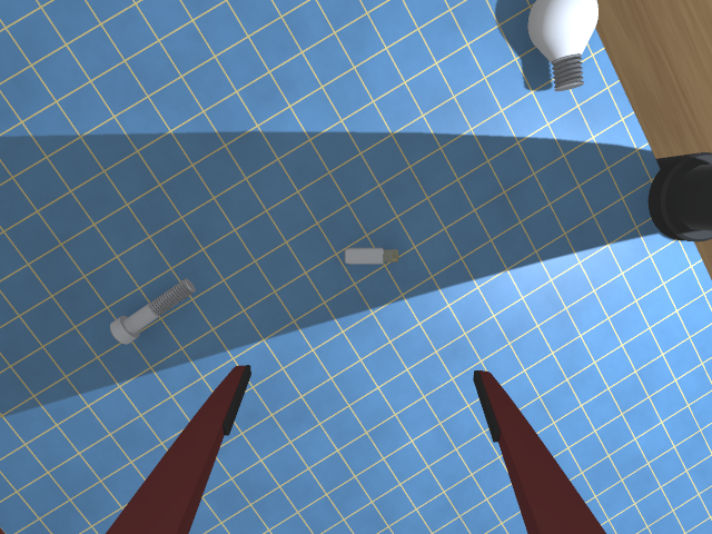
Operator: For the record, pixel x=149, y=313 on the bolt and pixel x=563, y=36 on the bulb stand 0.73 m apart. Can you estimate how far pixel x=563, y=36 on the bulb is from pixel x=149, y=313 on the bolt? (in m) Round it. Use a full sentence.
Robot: Taking depth into account, pixel x=149, y=313 on the bolt and pixel x=563, y=36 on the bulb are 0.73 m apart.
